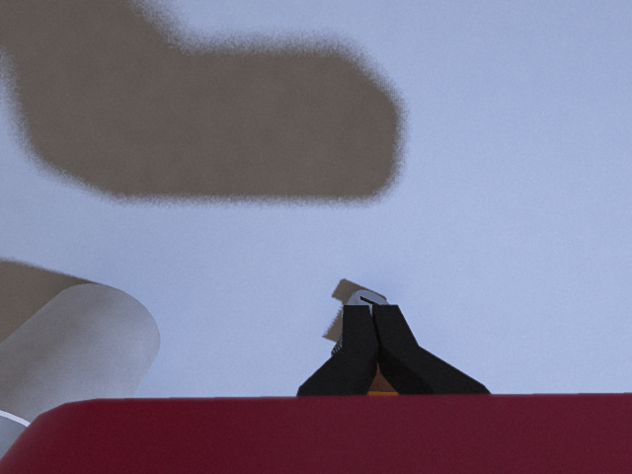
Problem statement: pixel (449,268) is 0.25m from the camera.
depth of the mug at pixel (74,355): 0.208m
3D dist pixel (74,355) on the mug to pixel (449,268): 0.214m
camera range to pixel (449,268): 0.25m
